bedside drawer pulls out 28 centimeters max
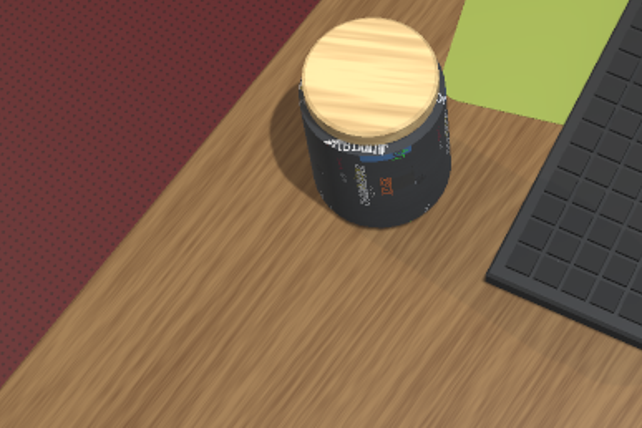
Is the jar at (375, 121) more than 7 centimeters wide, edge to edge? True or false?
True
